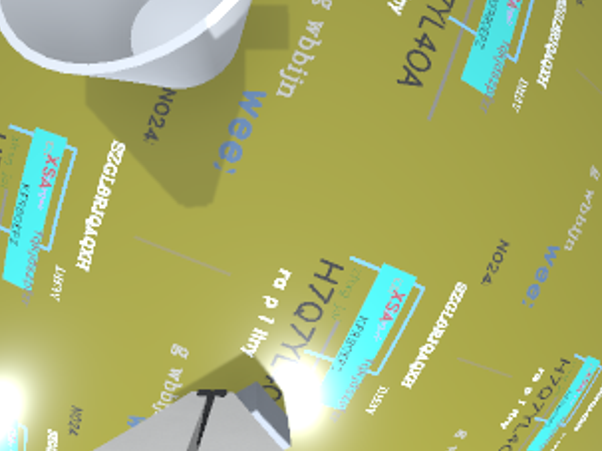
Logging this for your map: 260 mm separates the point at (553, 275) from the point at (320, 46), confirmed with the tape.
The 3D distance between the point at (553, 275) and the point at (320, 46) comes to 260 mm.
